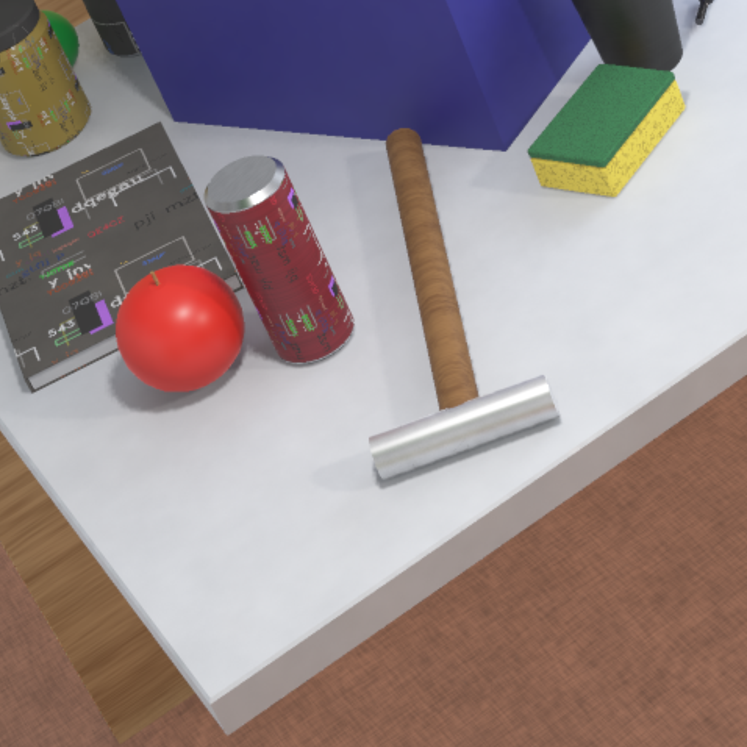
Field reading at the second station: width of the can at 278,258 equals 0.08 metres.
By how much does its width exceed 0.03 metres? 0.05 metres
